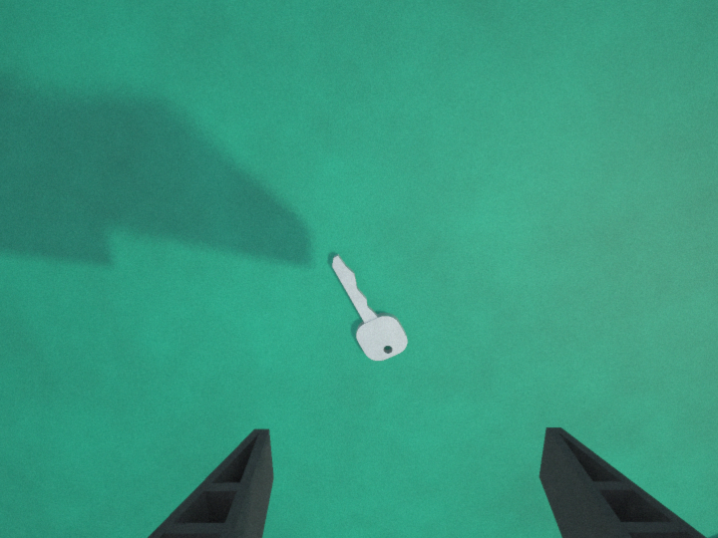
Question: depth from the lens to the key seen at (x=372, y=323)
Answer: 20.8 cm.

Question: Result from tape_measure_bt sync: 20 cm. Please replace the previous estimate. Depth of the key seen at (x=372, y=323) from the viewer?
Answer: 20 cm.

